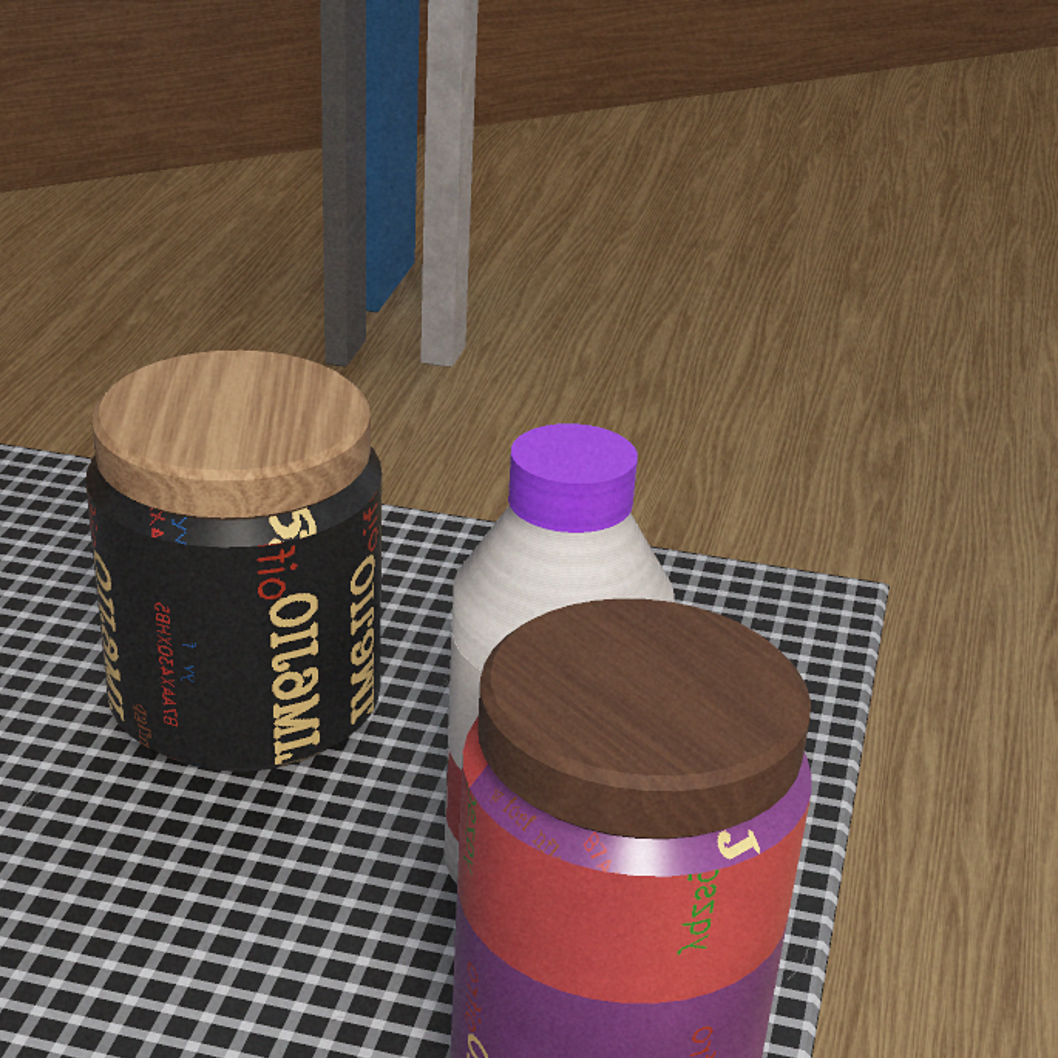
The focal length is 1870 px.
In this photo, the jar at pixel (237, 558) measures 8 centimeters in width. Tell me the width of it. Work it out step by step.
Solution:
Real size ≈ 8.0 cm (given)
No estimate is needed, so the answer is 8.0 cm.
